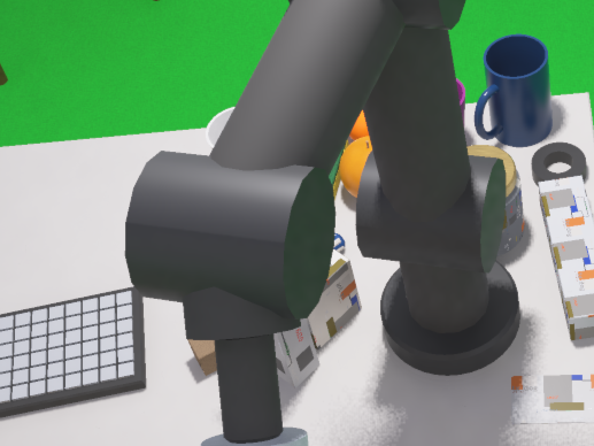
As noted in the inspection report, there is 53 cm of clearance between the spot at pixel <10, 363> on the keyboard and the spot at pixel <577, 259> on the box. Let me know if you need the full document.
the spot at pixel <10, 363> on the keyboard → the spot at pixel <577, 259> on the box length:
53 cm
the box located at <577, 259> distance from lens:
117.3 cm
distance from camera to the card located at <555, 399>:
112.5 cm
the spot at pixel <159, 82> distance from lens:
234.7 cm
